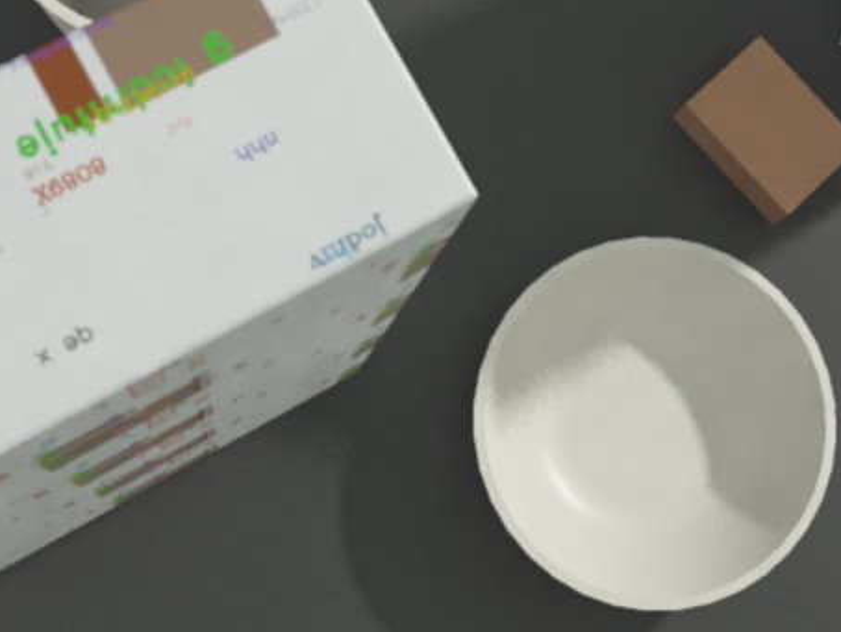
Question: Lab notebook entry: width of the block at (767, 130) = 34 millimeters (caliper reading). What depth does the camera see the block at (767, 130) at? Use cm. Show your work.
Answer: Physical size = 3.4 cm (your figure)
Opposite edges: (716, 76), (818, 186)
Apparent size = √((818 − 716)² + (186 − 76)²) = 150 px
Focal length ≈ 1890 px
Distance from the camera = focal length × physical size / apparent size = 1890 × 3.4 / 150 = 42.8 cm
